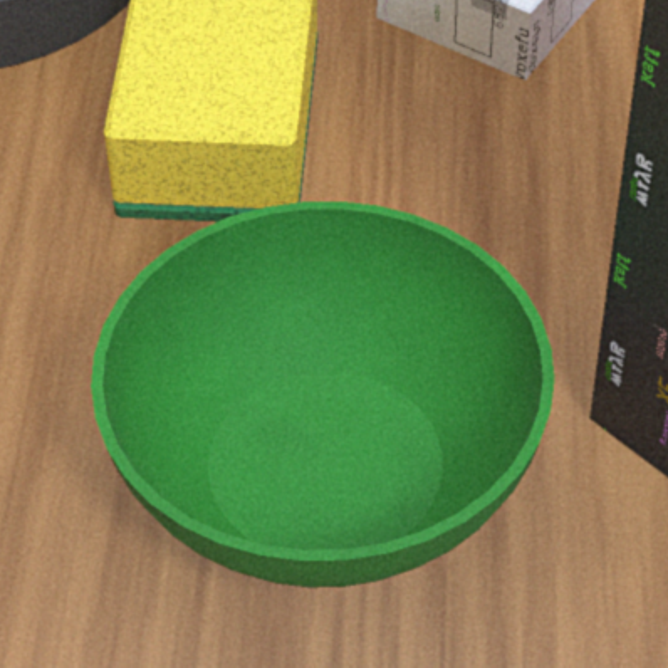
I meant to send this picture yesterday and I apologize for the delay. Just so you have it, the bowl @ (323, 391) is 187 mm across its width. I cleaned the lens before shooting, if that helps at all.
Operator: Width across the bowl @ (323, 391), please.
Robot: 187 mm
